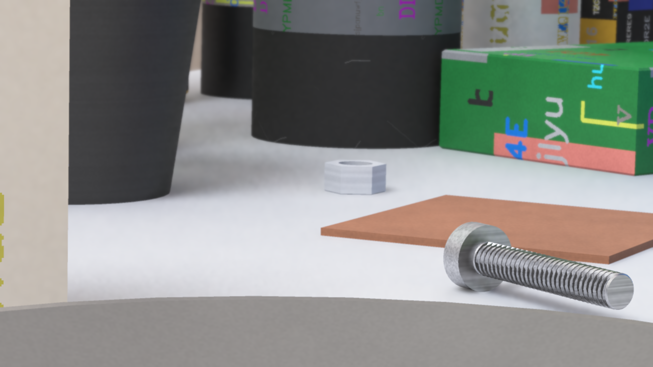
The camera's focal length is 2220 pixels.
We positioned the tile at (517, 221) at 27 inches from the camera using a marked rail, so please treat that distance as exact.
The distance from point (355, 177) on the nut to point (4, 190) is 13.1 inches.
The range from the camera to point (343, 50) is 35 inches.
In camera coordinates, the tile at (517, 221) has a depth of 27 inches.
